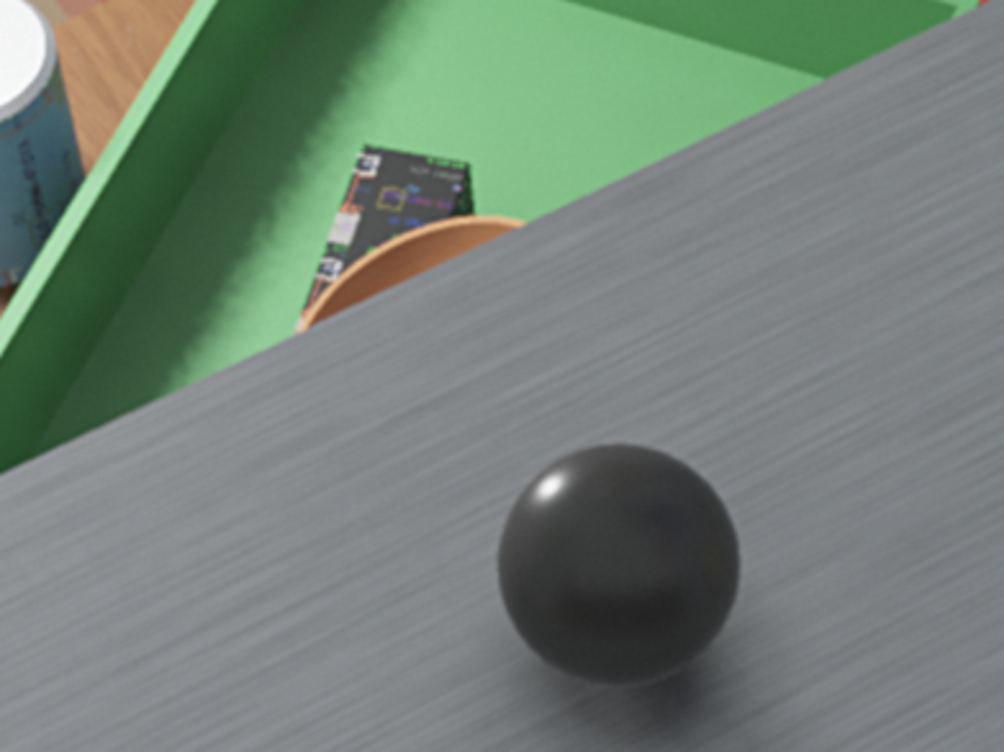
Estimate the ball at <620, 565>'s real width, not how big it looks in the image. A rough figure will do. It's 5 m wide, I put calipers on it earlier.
It looks closer to 5 centimetres, so I'd double-check that 5 m.
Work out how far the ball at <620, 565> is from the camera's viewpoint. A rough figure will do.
~93 centimetres
